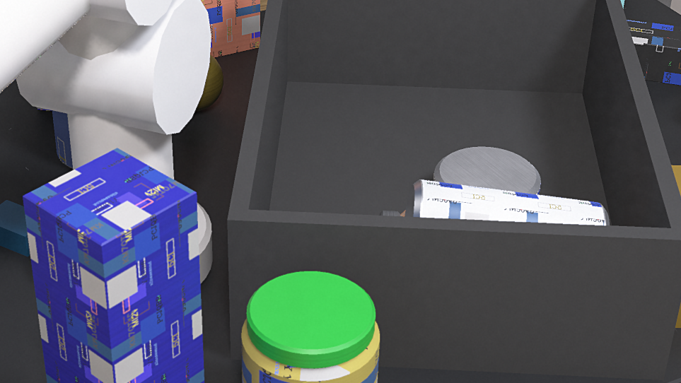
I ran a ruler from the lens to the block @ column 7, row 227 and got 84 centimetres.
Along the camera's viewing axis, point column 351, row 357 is 65.2 centimetres out.
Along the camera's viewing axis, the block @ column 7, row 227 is 84 centimetres out.
